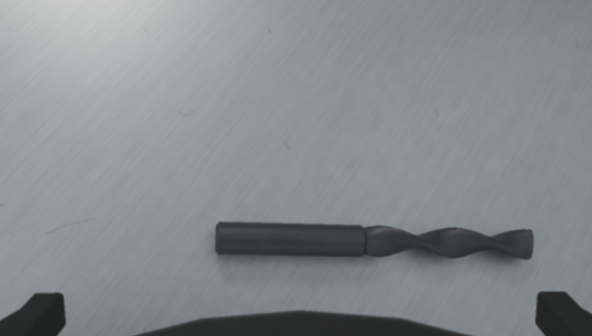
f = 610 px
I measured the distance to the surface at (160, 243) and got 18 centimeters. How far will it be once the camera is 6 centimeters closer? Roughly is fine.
That would be 12 centimeters.
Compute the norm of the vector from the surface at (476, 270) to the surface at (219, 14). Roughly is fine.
12 centimeters
